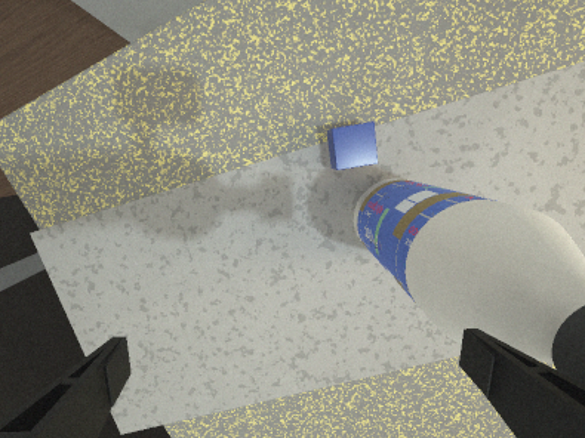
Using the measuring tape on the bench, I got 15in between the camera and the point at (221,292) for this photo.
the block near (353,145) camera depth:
13in
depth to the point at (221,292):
15in
